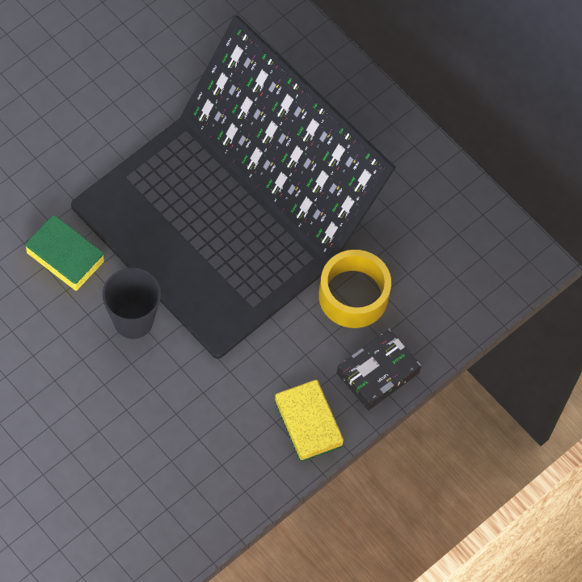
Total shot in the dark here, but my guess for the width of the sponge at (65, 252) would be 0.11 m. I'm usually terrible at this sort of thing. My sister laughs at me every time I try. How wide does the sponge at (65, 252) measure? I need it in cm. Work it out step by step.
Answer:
Distance from the camera ≈ 263.1 cm
Opposite edges: (50, 271), (79, 234)
Apparent size = √((79 - 50)² + (271 - 234)²) = 47 px
Focal length ≈ 1950 px
True size = distance from the camera × apparent size / focal length = 263.1 × 47 / 1950 = 6.3 cm
